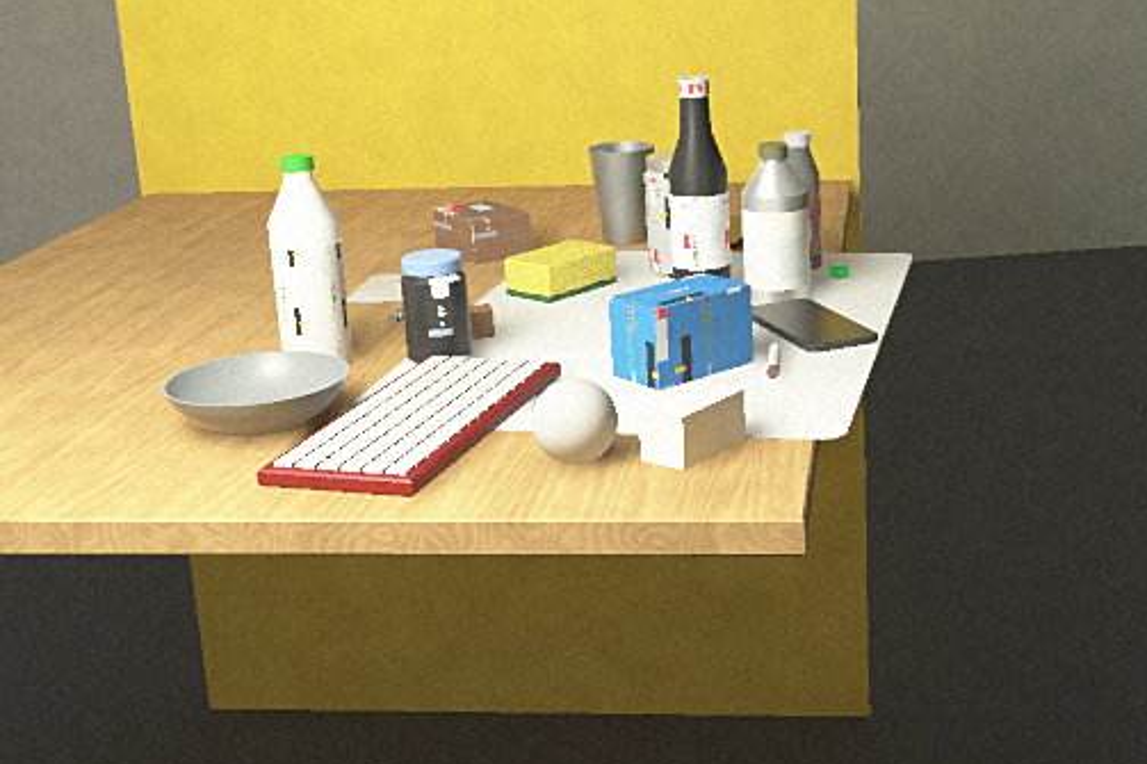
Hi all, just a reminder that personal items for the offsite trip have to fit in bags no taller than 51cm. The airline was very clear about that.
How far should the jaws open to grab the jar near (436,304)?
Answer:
6cm
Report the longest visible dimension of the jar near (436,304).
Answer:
10cm
